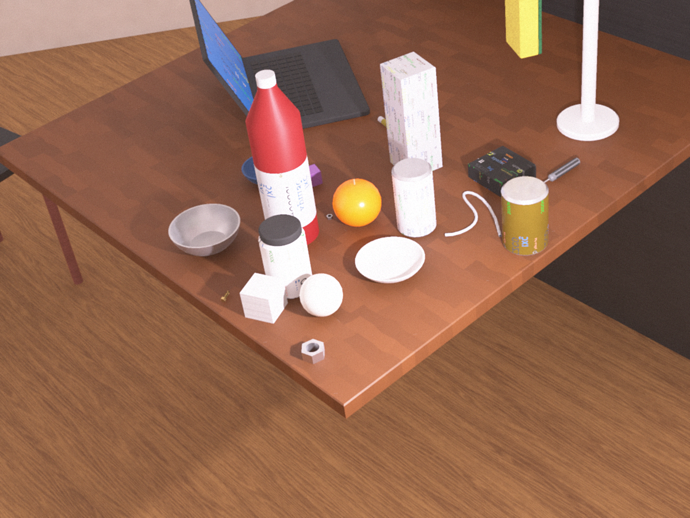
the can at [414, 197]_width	0.06 m
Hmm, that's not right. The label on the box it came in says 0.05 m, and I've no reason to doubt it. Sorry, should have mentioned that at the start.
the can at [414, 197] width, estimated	0.05 m
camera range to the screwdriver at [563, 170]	1.48 m
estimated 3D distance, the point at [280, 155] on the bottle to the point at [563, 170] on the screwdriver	0.41 m
